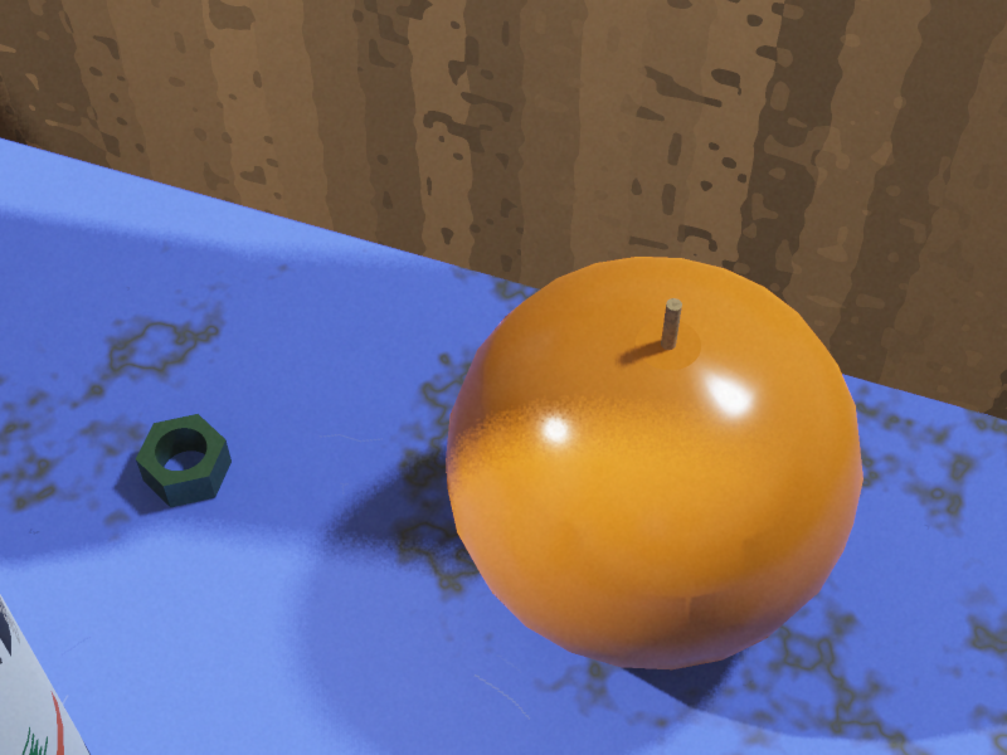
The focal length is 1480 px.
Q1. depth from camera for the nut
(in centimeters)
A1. 30.8

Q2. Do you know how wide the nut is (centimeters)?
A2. 1.8

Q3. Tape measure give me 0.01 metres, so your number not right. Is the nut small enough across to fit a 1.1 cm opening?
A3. yes

